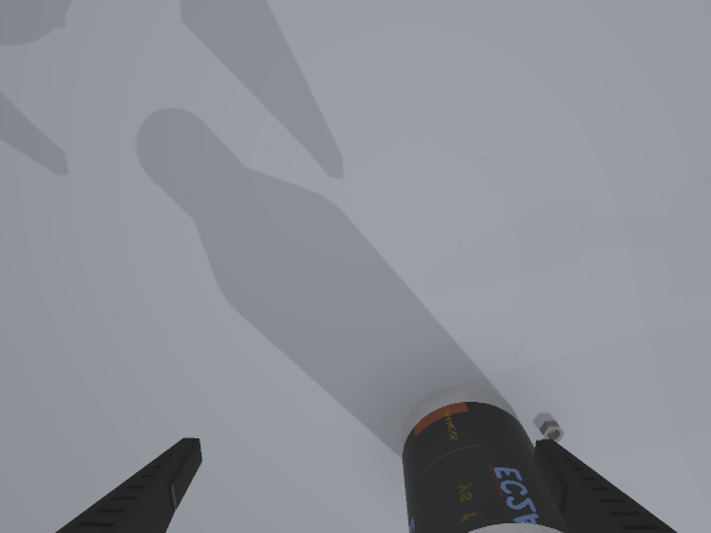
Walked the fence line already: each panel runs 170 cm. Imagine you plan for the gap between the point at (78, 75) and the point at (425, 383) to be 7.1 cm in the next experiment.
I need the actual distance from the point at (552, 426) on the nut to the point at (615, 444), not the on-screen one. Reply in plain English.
Between the point at (552, 426) on the nut and the point at (615, 444), the distance is 4.1 cm.

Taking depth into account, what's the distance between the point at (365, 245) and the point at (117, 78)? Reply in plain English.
A string stretched from the point at (365, 245) to the point at (117, 78) would measure 12.7 cm.

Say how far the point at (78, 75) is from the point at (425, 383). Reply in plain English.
Measured in 3D, the distance from the point at (78, 75) to the point at (425, 383) is 21 cm.

